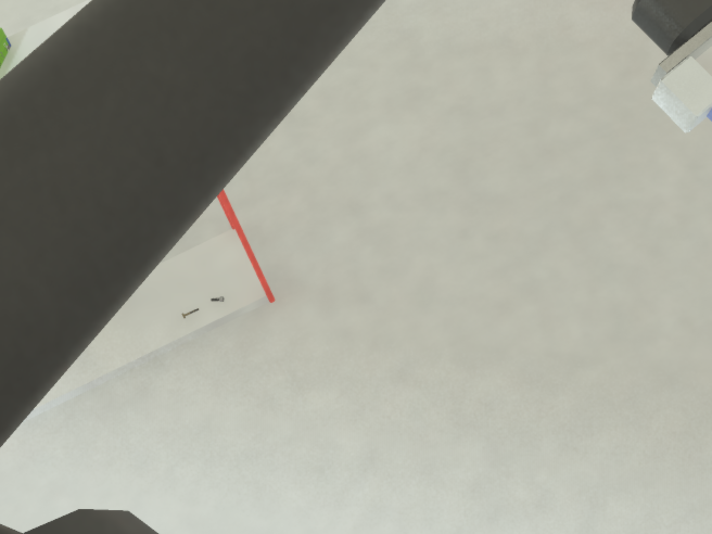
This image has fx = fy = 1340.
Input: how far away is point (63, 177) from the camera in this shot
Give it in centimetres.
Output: 37 cm
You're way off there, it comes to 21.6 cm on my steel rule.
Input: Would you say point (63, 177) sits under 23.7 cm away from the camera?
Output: yes
